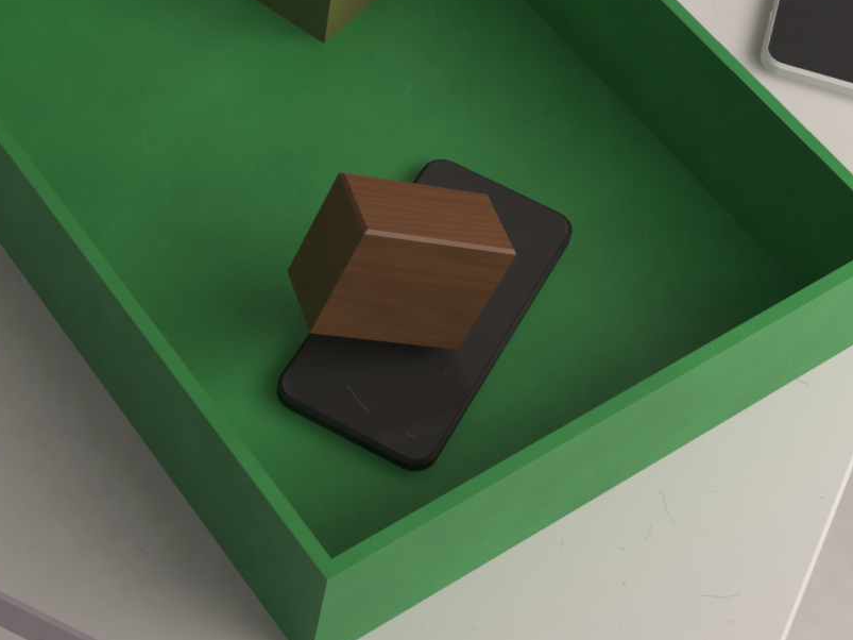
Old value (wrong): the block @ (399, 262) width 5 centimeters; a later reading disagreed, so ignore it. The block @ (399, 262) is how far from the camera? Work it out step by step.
True span ≈ 8.4 cm
Endpoints: (300, 248), (501, 279)
Apparent span = sqrt((501 - 300)^2 + (279 - 248)^2) = 203 px
Focal length ≈ 2020 px
Depth = focal length * true span / apparent span = 2020 * 8.4 / 203 = 83.6 cm
